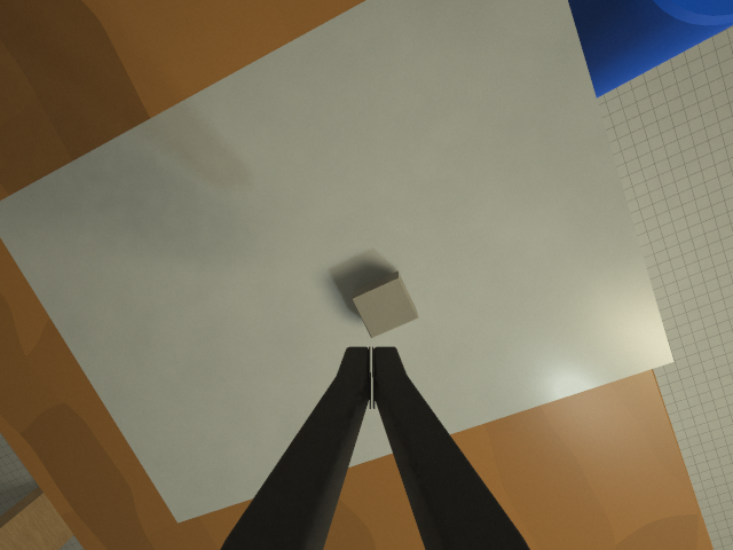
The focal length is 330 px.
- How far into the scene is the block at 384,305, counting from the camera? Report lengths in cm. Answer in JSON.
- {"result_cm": 21.2}
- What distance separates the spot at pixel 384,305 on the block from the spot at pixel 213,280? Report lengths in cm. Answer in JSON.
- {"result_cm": 12.8}
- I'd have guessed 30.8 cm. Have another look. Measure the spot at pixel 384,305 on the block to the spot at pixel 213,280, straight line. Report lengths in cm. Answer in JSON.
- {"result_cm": 12.8}
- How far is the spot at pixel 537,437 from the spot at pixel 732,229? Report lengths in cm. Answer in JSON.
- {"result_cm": 100.3}
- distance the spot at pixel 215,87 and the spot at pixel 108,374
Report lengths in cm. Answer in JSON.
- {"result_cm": 23.5}
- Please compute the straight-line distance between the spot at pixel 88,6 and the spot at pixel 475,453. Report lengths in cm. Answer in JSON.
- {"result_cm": 40.9}
